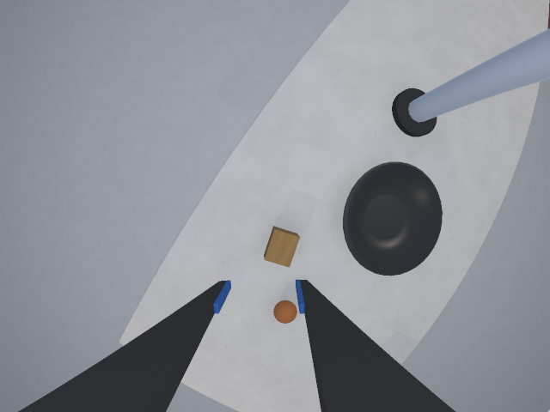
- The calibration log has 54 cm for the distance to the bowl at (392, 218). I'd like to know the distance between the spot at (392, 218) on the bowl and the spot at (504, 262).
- 196 cm
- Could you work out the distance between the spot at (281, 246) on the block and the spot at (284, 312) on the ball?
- 12.8 cm
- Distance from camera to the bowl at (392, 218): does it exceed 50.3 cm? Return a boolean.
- True
